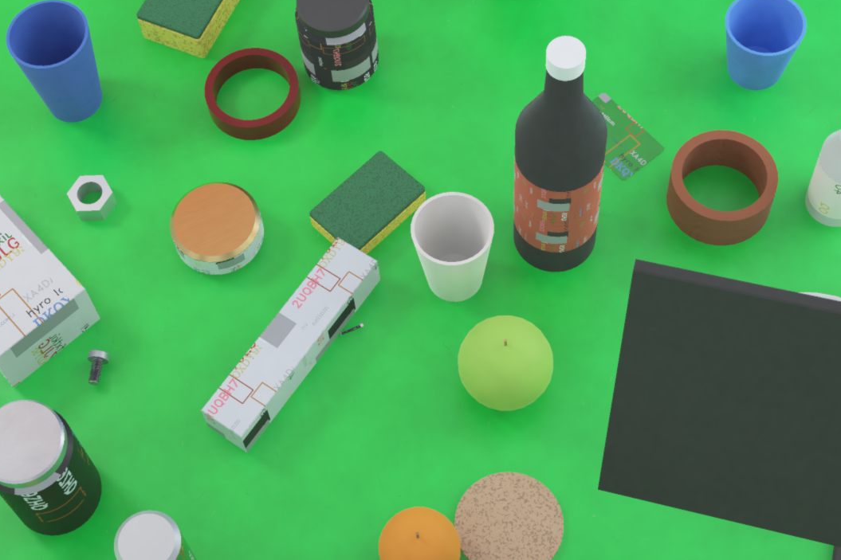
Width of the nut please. 0.04 metres
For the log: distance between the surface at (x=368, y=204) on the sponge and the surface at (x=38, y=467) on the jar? 0.4 metres
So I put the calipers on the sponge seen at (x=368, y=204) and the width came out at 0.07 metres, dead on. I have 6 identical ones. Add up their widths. 0.42 metres
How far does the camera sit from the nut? 1.65 metres
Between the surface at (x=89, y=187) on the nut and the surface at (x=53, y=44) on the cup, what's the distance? 0.16 metres
